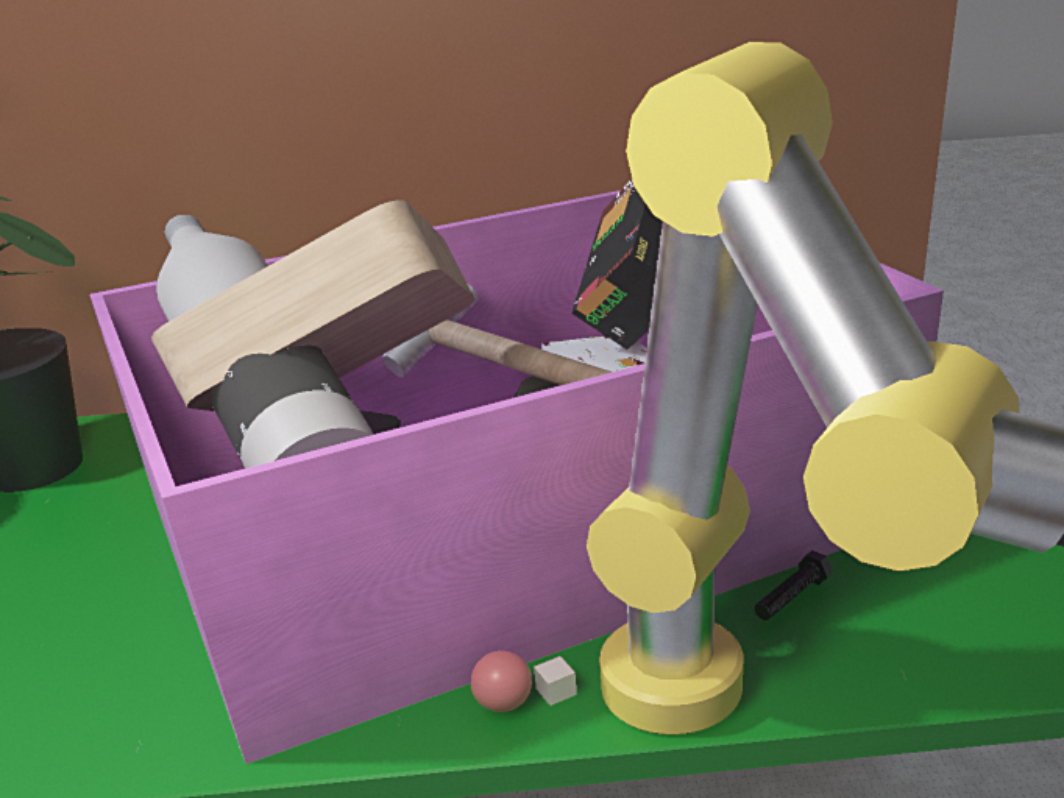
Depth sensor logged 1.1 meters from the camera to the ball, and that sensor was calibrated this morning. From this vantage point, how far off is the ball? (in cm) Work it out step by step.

Distance from the camera = 110.0 cm (from the question)
Answer: 110.0 cm
